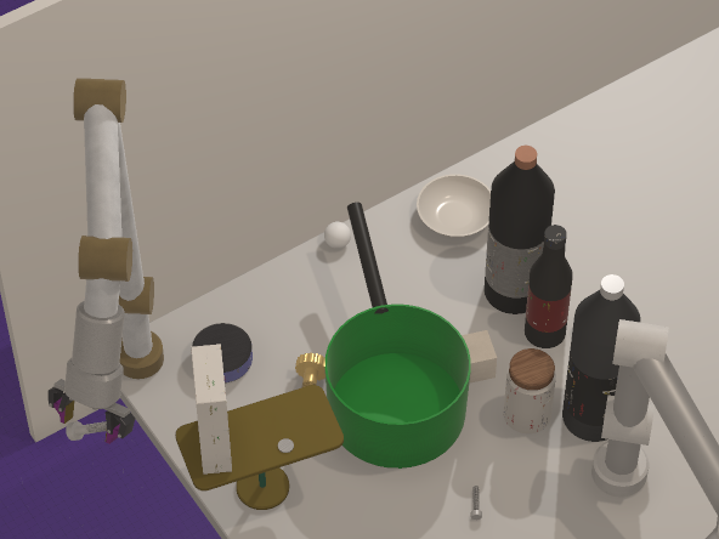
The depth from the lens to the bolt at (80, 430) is 2.86 m.
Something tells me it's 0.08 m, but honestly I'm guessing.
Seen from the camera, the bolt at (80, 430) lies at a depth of 2.86 m.
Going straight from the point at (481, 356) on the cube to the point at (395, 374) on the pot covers 0.13 m.
